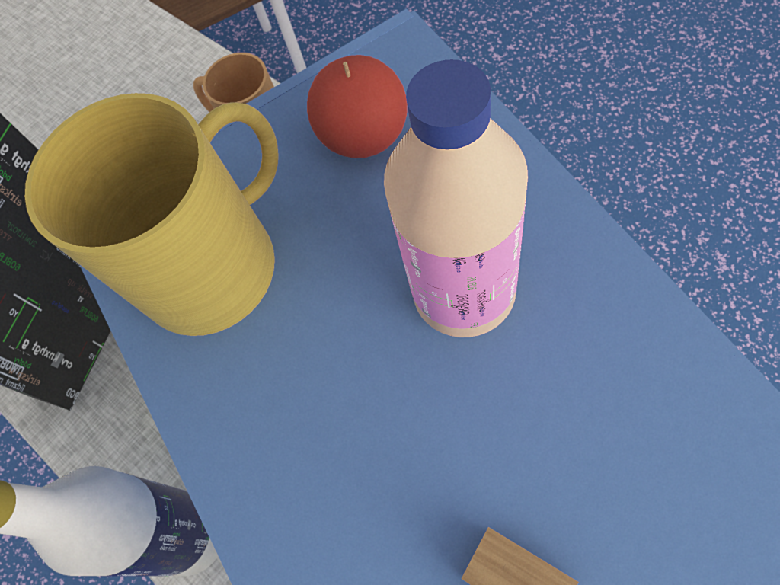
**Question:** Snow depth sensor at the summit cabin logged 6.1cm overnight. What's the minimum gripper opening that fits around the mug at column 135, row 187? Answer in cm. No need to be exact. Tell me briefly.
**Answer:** 12cm or so.

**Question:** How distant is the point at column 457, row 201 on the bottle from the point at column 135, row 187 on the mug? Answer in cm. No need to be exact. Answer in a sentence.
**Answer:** That's roughly 23cm.

